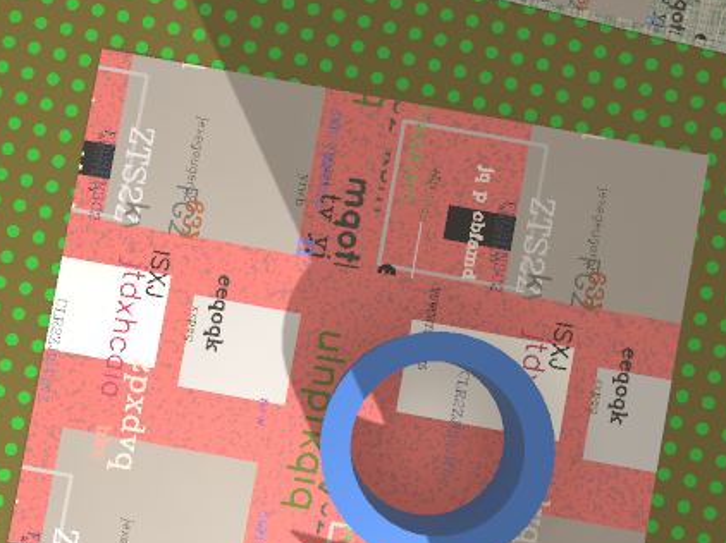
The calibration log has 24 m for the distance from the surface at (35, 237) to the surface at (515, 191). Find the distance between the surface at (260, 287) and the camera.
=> 42 centimeters
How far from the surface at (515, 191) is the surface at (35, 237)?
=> 24 m can't be right. It looks like about 23.9 centimeters.
